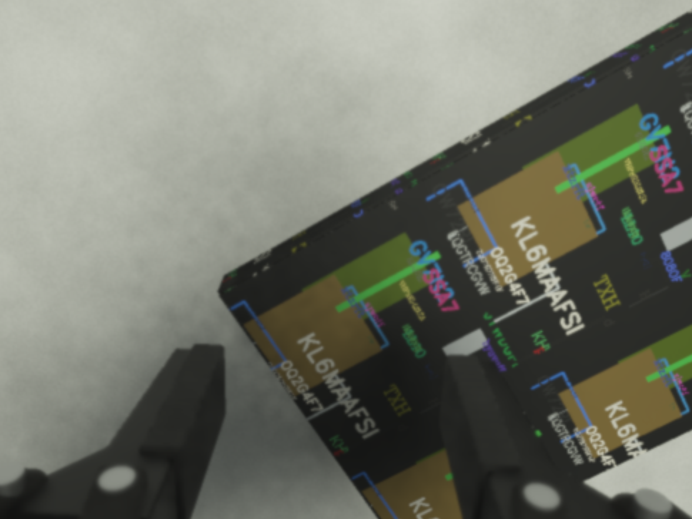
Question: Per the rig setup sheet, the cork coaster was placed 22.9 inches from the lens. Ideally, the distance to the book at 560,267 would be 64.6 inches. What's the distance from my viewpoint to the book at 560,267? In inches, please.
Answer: 7 inches

